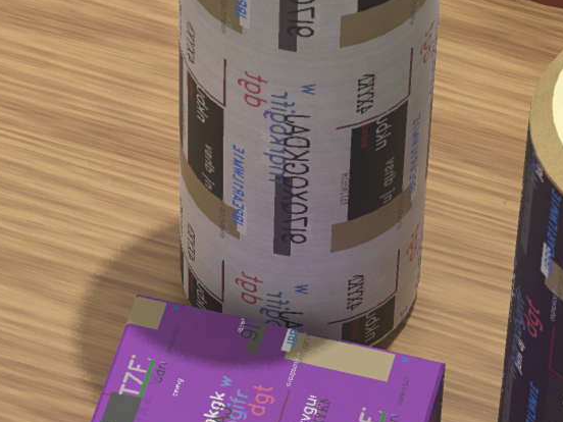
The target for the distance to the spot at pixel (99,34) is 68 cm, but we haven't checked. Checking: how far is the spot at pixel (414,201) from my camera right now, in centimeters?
85

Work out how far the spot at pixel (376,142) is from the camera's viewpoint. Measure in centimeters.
81.9

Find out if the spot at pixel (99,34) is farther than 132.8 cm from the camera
No

